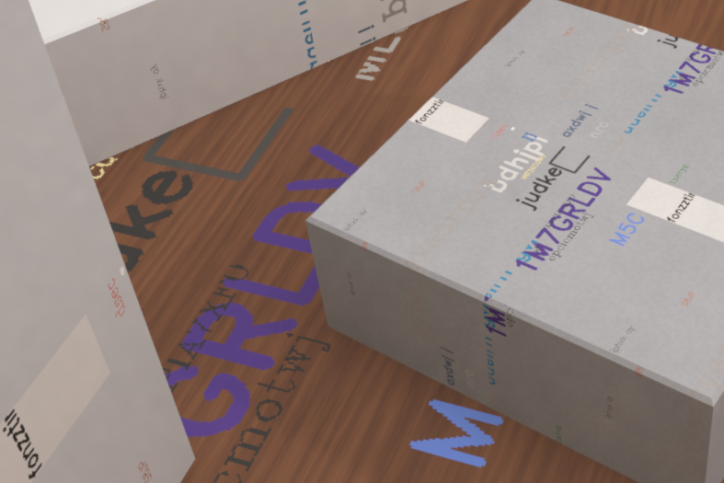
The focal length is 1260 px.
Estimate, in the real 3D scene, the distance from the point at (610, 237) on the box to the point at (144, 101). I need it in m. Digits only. 0.125
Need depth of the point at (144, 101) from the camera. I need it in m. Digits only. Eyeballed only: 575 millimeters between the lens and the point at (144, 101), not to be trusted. 0.296
